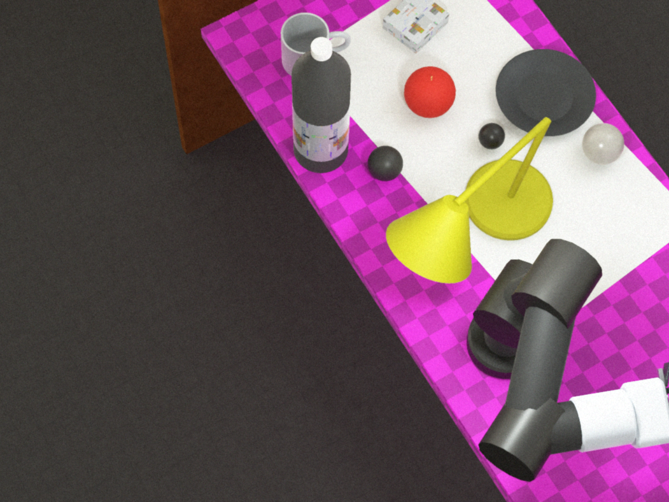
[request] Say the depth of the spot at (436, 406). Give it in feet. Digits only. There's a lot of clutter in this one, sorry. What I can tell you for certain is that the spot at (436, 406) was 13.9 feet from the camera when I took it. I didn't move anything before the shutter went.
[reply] 13.9
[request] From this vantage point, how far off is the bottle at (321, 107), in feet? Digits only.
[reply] 10.6
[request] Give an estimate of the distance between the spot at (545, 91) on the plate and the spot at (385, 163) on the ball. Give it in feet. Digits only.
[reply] 1.4
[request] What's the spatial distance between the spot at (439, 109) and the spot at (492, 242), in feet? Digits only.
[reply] 1
